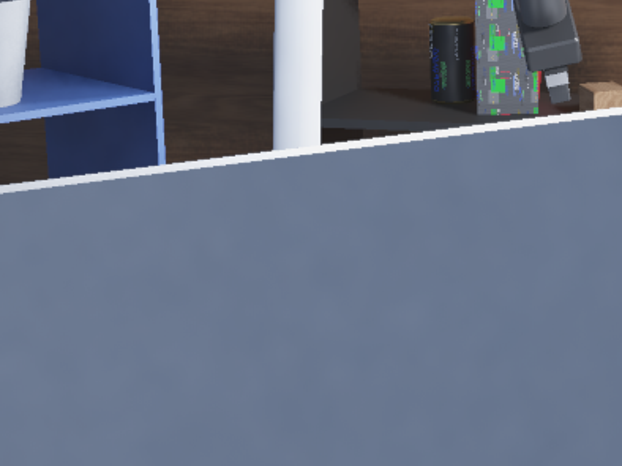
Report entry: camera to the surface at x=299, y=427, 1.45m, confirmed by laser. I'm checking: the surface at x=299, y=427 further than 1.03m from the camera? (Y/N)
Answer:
Y.
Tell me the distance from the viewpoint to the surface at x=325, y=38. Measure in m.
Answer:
3.77m.
